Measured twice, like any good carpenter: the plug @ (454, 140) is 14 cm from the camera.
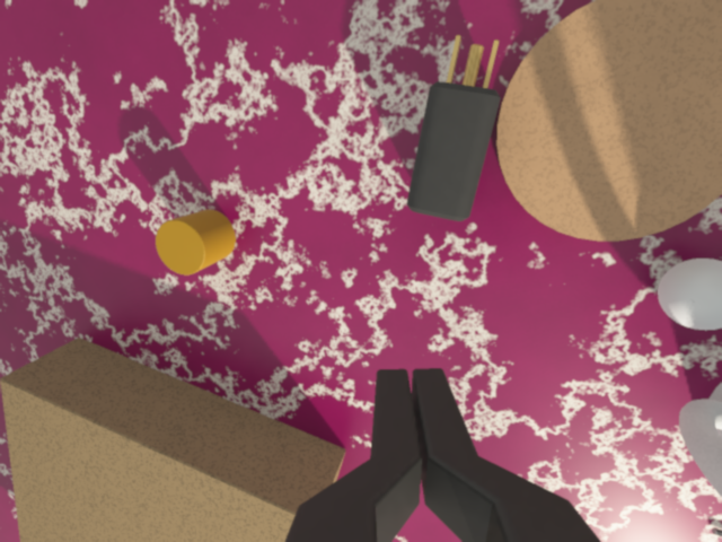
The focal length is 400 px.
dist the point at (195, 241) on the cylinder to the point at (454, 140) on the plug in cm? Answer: 12.6 centimetres
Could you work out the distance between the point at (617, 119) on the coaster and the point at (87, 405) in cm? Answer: 29.4 centimetres
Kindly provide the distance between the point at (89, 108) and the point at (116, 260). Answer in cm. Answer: 8.5 centimetres
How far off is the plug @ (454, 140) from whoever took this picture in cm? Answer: 14 centimetres
